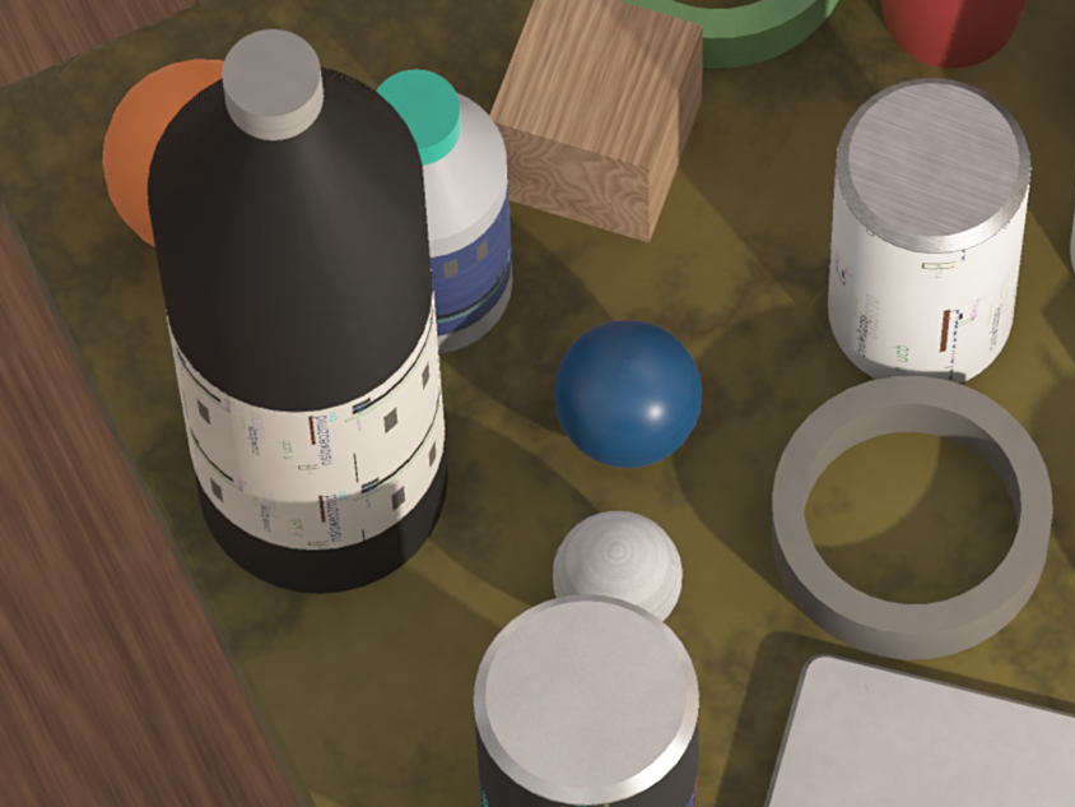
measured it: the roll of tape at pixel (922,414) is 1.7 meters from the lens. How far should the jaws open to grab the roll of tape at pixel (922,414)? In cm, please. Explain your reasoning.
Depth = 170.0 cm (given)
Endpoints: (772, 497), (1049, 537)
Span in the image = √((1049 − 772)² + (537 − 497)²) = 280 px
Focal length ≈ 6190 px
Physical span = depth × span in the image ÷ focal length = 170.0 × 280 ÷ 6190 = 7.7 cm
